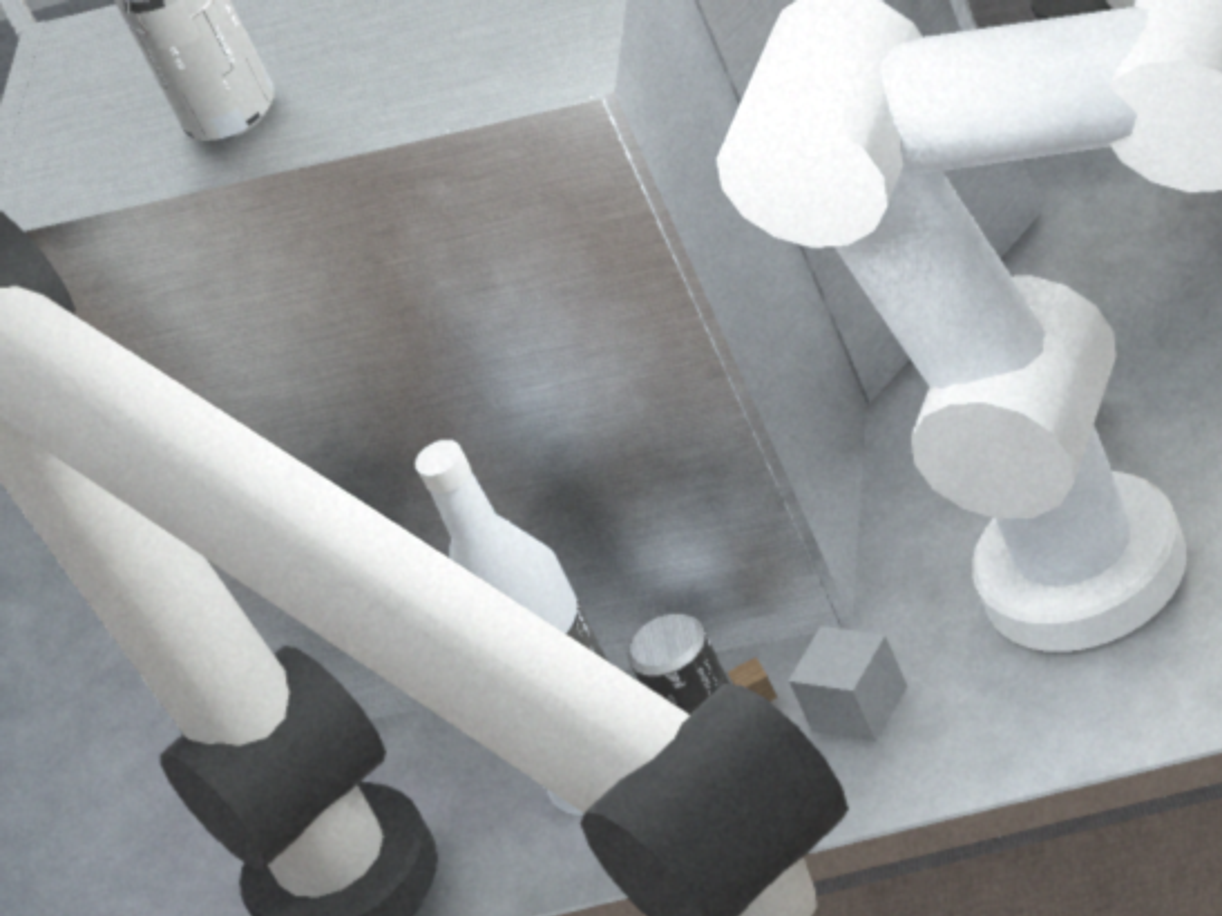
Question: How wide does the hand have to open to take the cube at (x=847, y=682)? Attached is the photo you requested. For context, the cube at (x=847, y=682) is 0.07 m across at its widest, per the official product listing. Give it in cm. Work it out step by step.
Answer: Actual size ≈ 7.0 cm (your figure)
Answer: 7.0 cm
